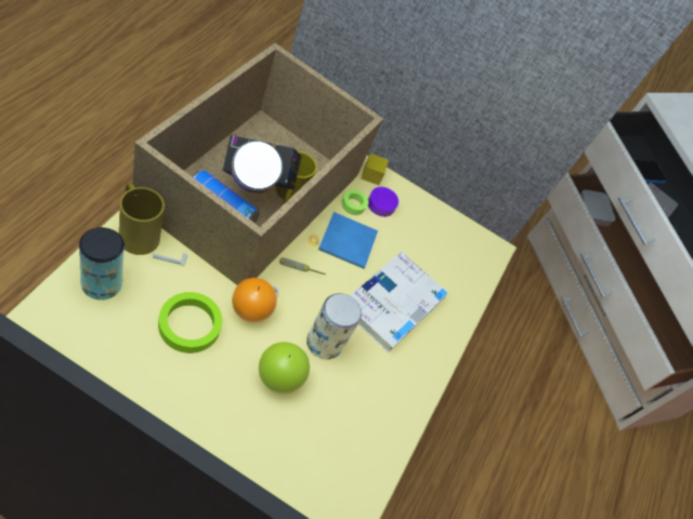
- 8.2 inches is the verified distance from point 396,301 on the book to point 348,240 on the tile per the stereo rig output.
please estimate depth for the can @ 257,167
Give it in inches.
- 63.3 inches
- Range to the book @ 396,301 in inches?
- 68.7 inches
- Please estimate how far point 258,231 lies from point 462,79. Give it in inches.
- 33.1 inches
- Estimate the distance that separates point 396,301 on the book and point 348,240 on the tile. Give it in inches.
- 8.2 inches
